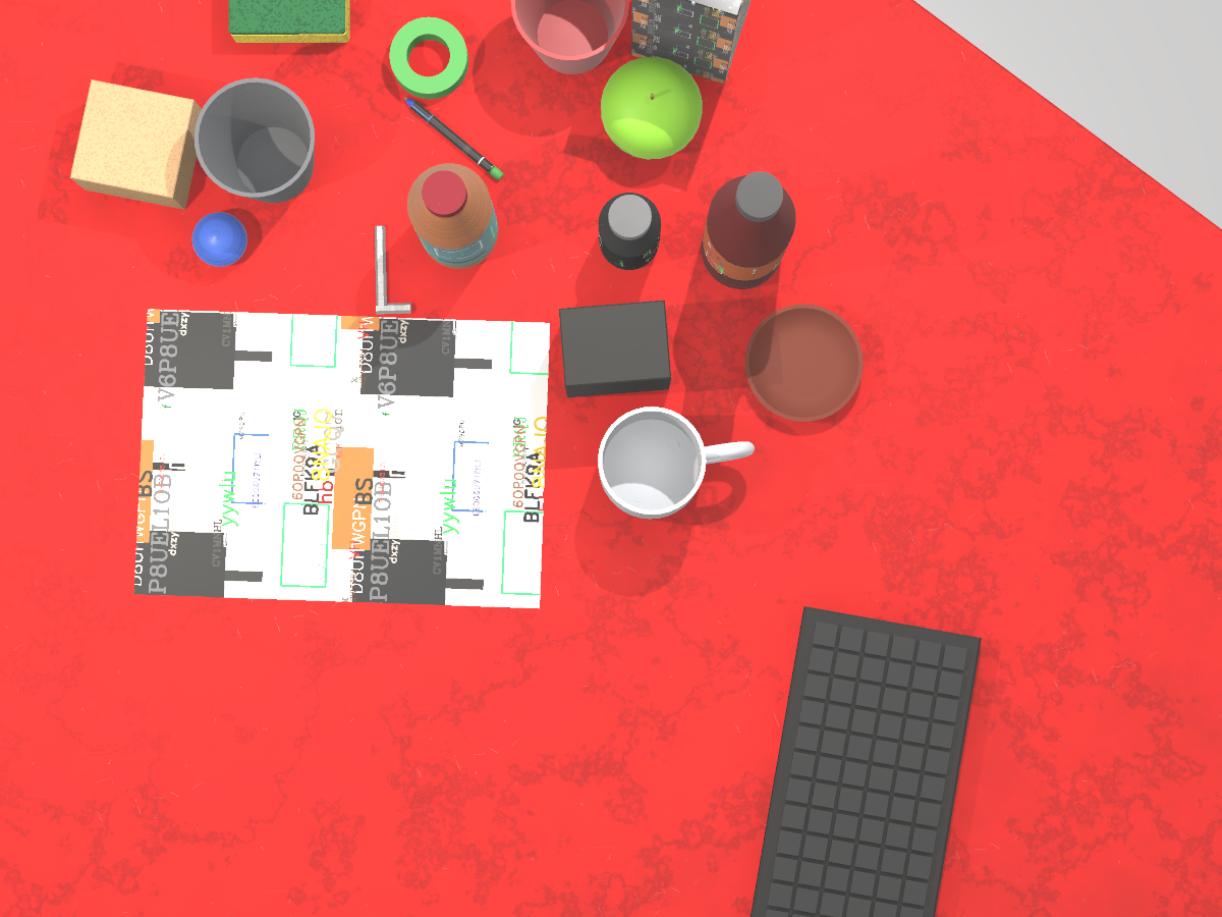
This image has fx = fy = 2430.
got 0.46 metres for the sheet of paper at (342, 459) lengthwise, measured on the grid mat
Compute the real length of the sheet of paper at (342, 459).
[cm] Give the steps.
Real span = 46.0 cm (from the question)
No estimate is needed, so the answer is 46.0 cm.
